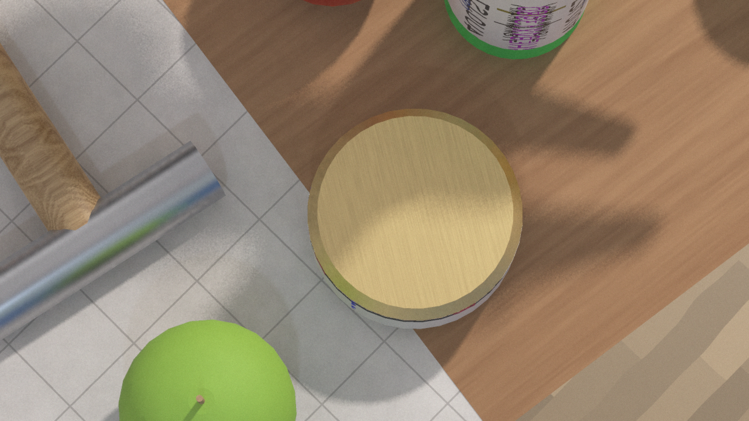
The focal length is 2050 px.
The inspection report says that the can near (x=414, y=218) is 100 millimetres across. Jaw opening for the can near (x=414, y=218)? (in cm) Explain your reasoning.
Real size ≈ 10.0 cm (as stated)
No estimate is needed, so the answer is 10.0 cm.
